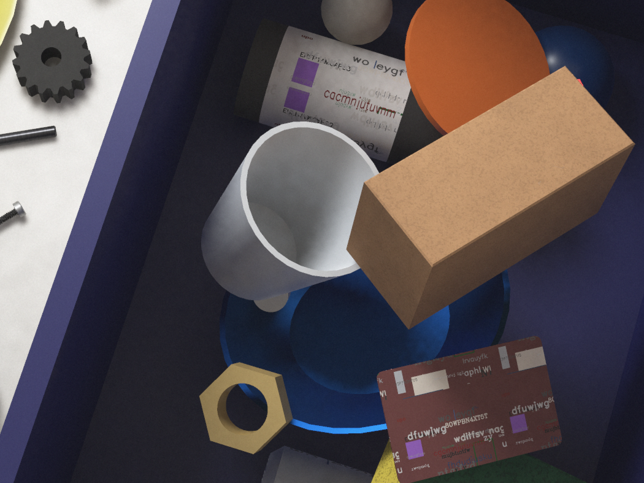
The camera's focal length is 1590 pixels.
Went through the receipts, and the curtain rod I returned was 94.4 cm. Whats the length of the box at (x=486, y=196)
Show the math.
Depth ≈ 73.2 cm
Endpoints: (362, 270), (610, 117)
Size in pixels = sqrt((610 - 362)^2 + (270 - 117)^2) = 291 px
Actual size = depth * size in pixels / focal length = 73.2 * 291 / 1590 = 13.4 cm
